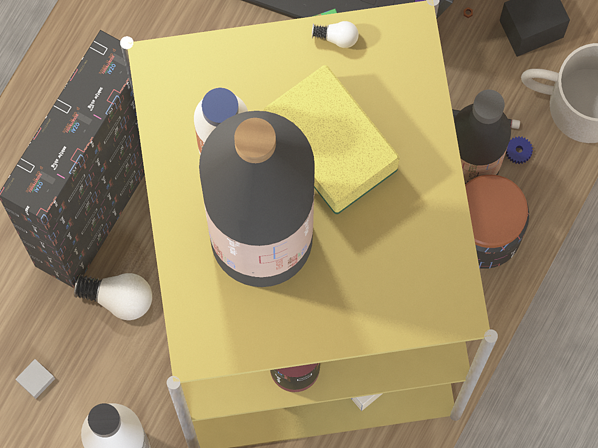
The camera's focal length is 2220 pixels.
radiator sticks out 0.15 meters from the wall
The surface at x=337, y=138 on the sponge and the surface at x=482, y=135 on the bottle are 0.3 meters apart.
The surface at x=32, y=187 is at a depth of 2.1 meters.
